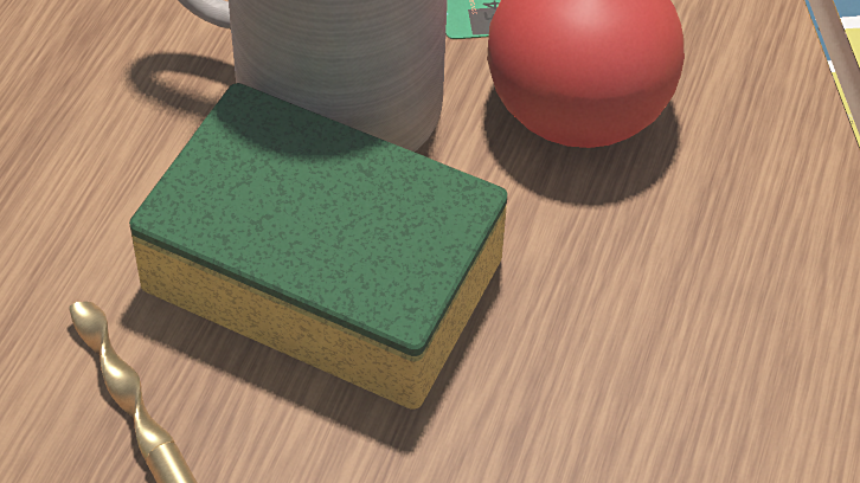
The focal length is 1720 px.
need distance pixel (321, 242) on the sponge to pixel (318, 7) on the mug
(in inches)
It comes to 3 inches.
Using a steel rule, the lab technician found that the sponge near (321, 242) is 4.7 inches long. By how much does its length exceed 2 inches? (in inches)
Going by the figure you gave, it's 2.7 inches.
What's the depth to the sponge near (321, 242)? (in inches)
The camera is 23.4 inches from the sponge near (321, 242).
